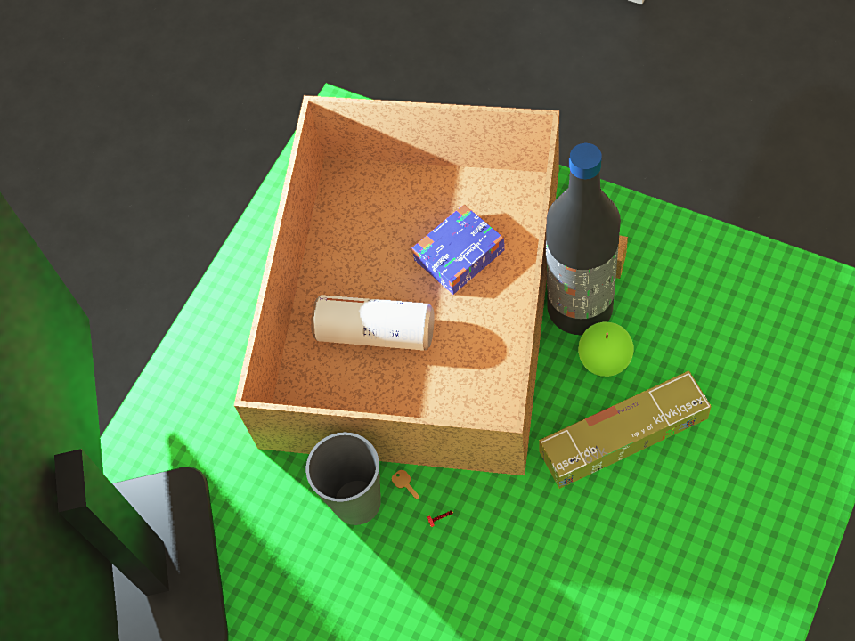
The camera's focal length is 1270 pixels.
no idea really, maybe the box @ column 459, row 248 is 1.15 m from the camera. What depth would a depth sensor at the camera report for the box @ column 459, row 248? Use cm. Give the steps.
Physical size ≈ 9.0 cm
Edges: (429, 273), (487, 224)
Size in the image = √((487 - 429)² + (273 - 224)²) = 76 px
Depth = focal length · physical size / size in the image = 1270 · 9.0 / 76 = 150.4 cm
